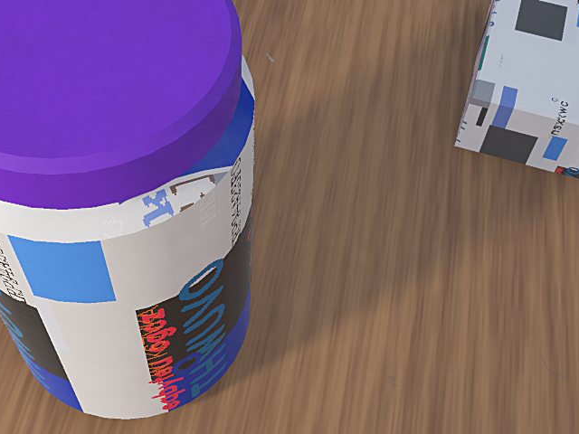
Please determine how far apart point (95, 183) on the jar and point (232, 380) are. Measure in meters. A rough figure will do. 0.12
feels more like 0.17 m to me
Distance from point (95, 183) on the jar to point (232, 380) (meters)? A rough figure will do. 0.12
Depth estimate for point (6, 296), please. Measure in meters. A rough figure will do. 0.18
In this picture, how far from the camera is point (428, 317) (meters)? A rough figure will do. 0.27
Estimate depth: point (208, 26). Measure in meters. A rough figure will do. 0.16
